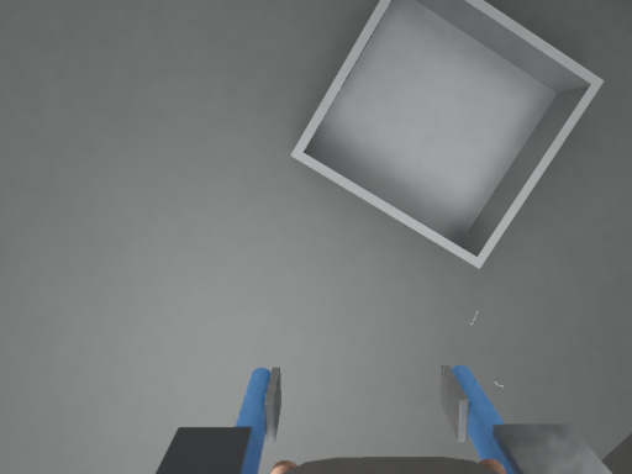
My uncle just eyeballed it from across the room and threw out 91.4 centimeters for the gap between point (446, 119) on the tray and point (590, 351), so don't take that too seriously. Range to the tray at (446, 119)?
29.7 centimeters
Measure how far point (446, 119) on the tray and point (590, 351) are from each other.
19.5 centimeters
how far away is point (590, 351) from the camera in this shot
32.8 centimeters
